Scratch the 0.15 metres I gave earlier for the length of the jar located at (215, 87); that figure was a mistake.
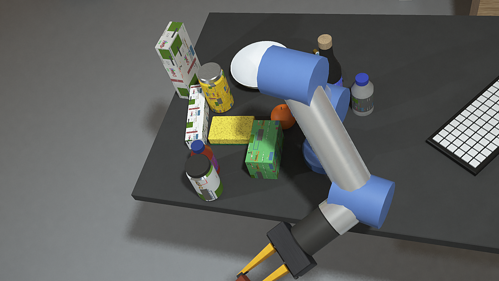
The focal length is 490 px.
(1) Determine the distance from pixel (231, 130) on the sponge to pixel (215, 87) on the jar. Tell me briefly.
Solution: approx 0.11 metres
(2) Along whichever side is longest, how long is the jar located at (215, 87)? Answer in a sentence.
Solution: It measures roughly 0.14 metres.
